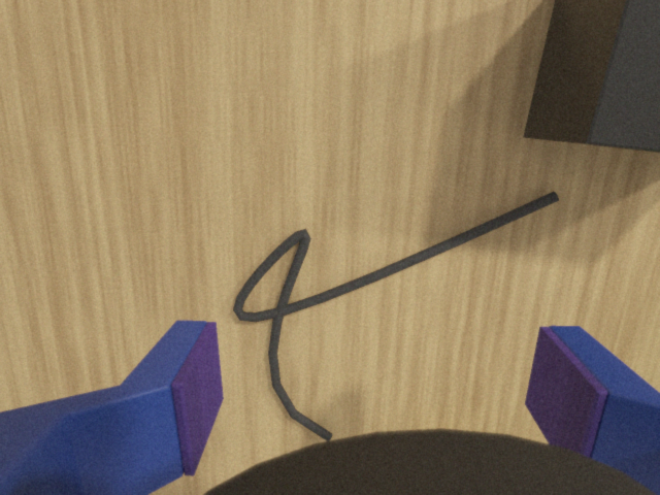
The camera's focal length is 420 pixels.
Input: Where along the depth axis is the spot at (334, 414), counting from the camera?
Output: 0.187 metres
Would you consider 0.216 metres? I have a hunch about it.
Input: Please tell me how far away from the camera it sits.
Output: 0.187 metres
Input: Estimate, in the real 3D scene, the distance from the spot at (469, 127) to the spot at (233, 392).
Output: 0.145 metres
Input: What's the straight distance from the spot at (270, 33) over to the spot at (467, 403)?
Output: 0.166 metres
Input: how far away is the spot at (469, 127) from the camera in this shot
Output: 0.15 metres
